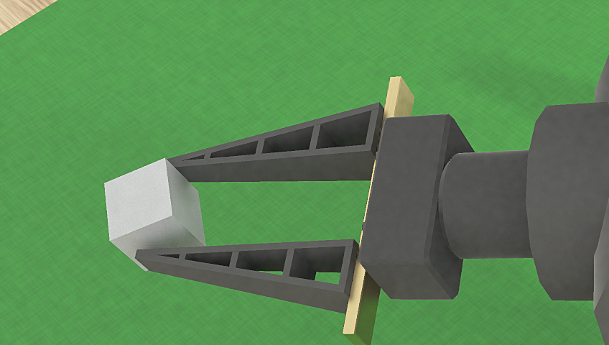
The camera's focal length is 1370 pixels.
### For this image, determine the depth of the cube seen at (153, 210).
The range from the camera to the cube seen at (153, 210) is 62.8 cm.

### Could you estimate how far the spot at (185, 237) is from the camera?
Seen from the camera, the spot at (185, 237) lies at a depth of 63.8 cm.

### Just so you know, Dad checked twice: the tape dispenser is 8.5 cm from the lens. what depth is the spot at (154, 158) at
The depth of the spot at (154, 158) is 93.2 cm.

